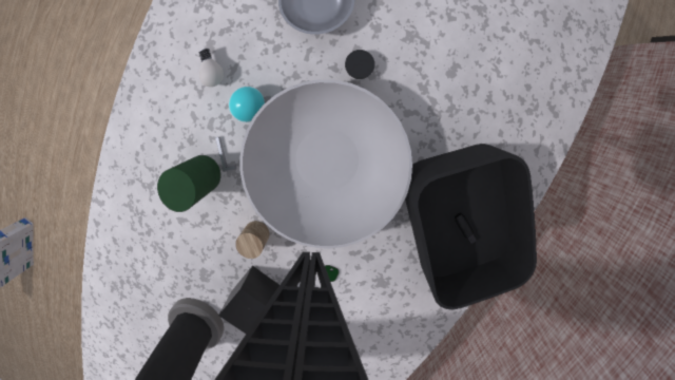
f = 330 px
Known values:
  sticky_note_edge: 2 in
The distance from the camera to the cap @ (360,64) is 13 in.
